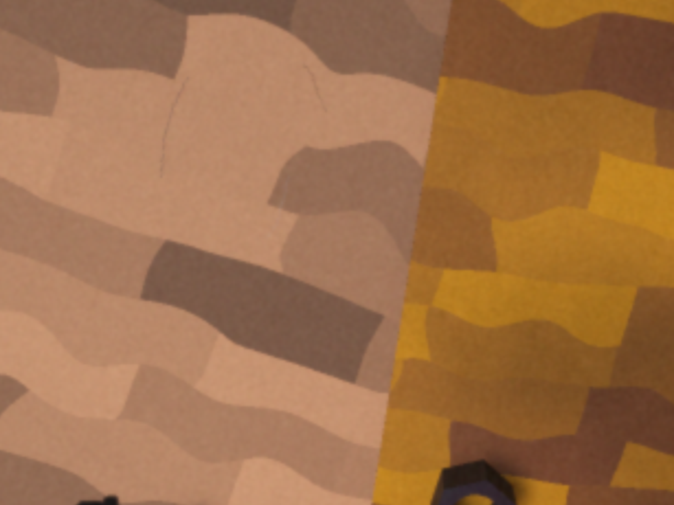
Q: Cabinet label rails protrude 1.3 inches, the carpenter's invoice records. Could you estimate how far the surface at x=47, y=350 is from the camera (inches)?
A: Its depth is about 8.8 inches.
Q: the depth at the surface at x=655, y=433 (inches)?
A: Its depth is about 8.6 inches.
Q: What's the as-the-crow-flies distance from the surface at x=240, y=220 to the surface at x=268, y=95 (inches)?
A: roughly 1.2 inches
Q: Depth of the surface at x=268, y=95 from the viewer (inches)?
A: Depth: 7.9 inches.
